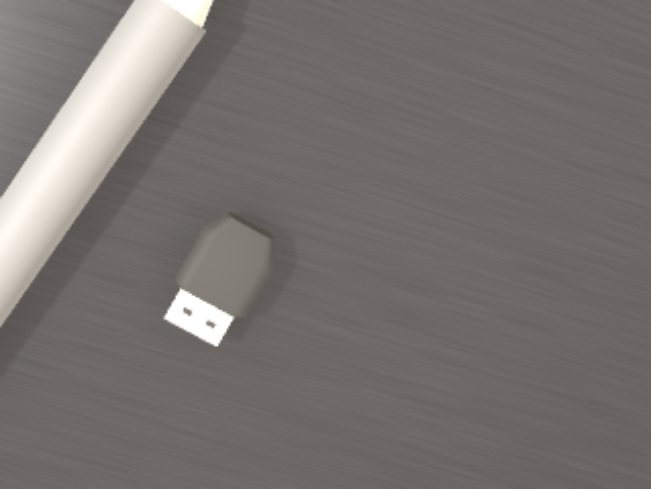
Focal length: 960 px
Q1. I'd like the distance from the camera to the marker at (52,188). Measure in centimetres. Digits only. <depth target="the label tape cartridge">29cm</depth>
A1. 20.4

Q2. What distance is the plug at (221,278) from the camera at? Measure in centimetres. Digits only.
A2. 21.8

